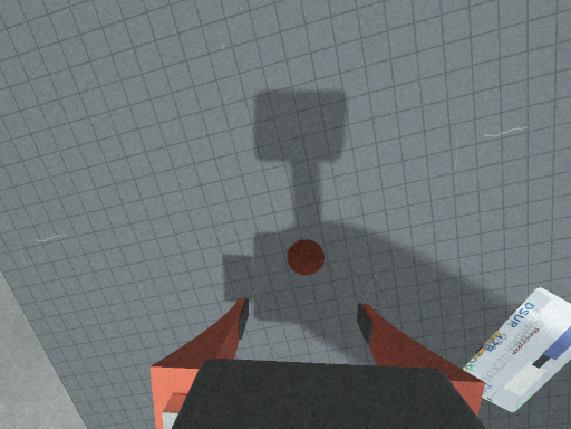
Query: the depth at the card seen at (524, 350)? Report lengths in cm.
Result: Around 14.4 cm.
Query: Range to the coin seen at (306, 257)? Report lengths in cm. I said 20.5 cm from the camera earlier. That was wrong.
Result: Around 13.6 cm.
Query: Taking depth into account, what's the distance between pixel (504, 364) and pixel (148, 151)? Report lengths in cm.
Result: Around 27.1 cm.
